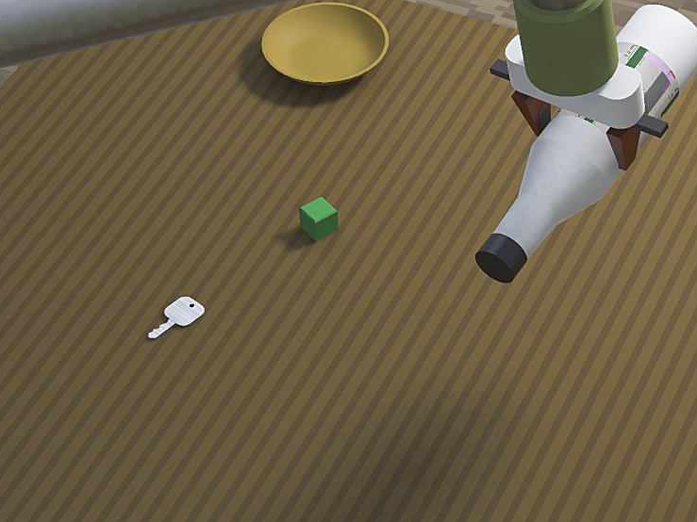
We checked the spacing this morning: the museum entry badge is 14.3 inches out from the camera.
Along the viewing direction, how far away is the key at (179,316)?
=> About 63.9 inches
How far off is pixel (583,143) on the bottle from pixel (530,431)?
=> About 9.3 inches
